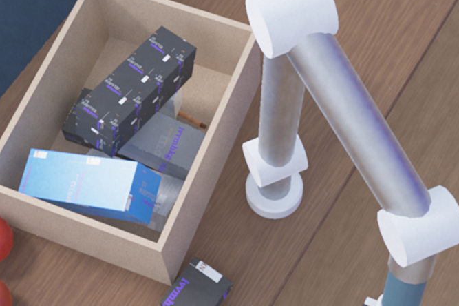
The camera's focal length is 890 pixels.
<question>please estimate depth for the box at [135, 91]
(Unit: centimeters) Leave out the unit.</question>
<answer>134</answer>
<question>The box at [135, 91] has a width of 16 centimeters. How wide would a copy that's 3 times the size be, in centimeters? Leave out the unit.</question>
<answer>48</answer>
